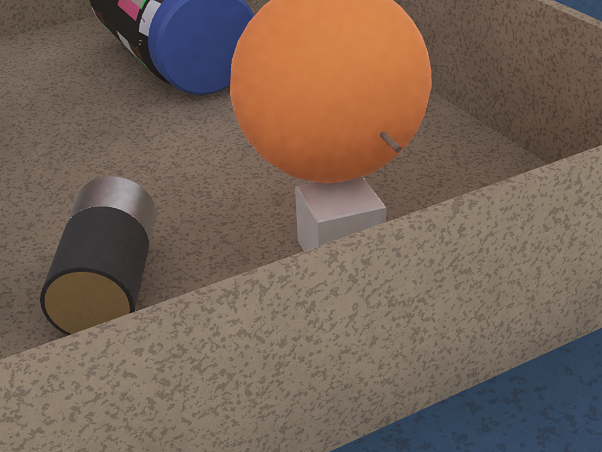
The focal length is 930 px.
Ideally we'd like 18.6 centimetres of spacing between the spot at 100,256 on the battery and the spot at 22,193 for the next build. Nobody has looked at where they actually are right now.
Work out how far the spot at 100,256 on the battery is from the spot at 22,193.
It's about 11.7 centimetres.
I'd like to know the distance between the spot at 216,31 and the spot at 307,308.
I get 25.6 centimetres.
